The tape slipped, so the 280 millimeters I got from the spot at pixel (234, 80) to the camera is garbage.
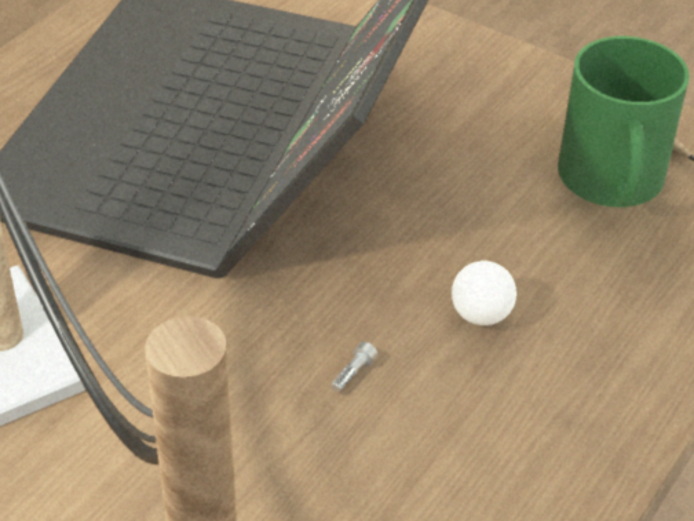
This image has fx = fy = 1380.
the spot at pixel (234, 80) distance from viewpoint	1104 millimeters
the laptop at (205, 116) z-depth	1071 millimeters
